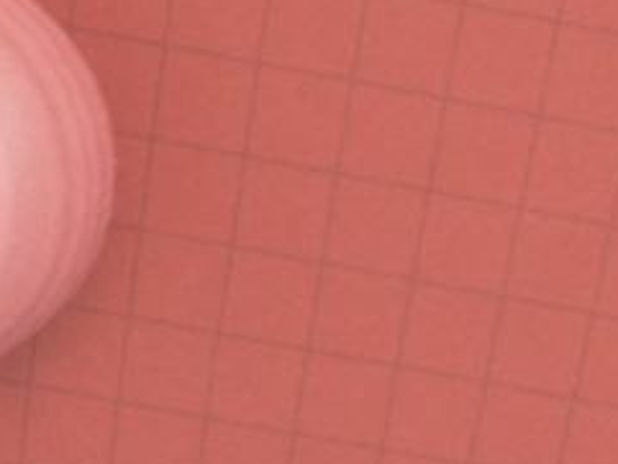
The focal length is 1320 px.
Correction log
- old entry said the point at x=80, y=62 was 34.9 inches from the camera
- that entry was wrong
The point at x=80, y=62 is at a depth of 8.4 inches.
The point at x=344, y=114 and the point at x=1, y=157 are 2.8 inches apart.
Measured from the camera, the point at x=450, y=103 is 9.3 inches away.
